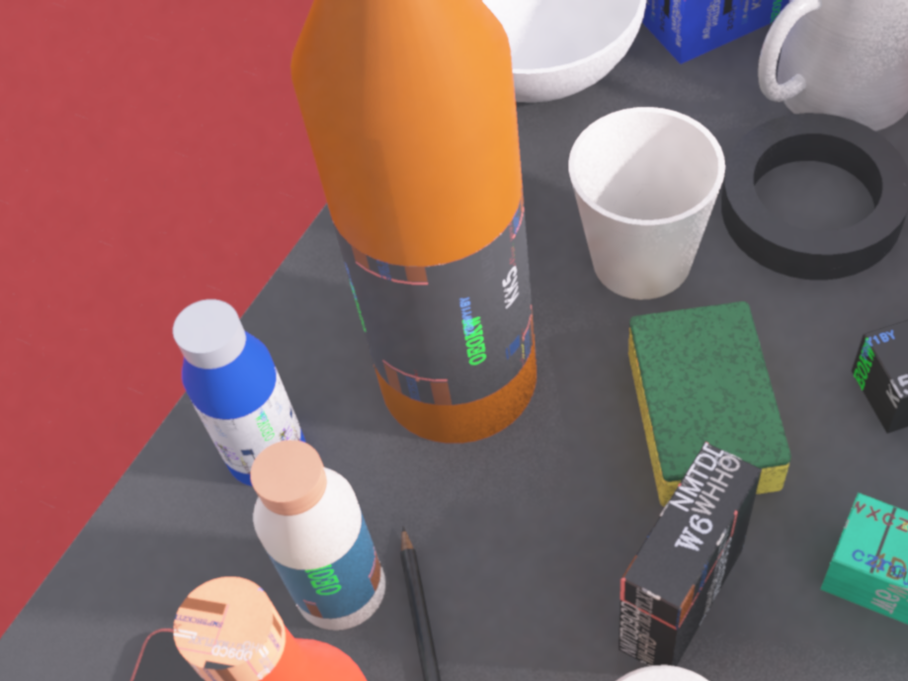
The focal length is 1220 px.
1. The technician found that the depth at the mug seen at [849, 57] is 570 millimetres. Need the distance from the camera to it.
570 millimetres
